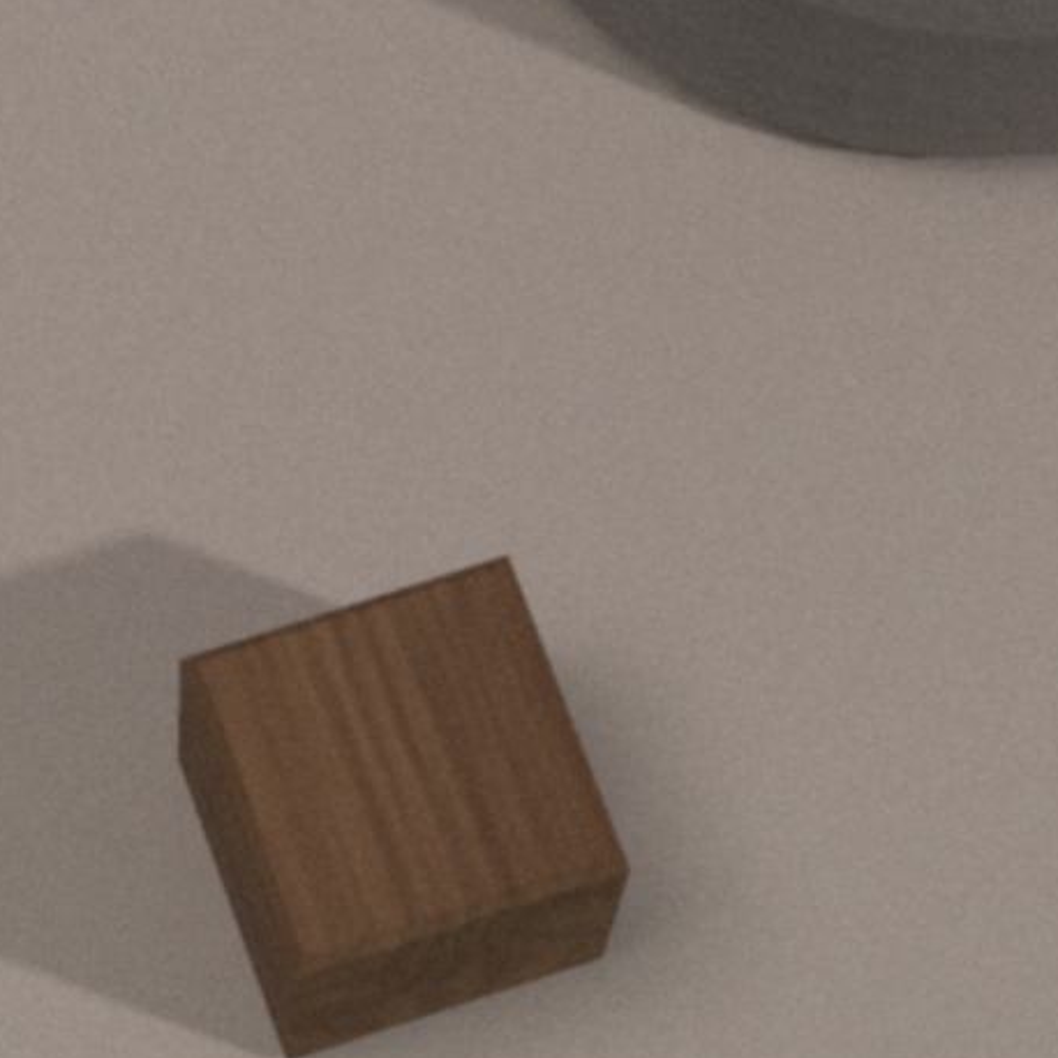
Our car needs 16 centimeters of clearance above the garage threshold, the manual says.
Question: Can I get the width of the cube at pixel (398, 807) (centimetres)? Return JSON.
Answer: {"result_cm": 3.6}

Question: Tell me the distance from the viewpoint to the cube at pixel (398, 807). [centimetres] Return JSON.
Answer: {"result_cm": 45.1}

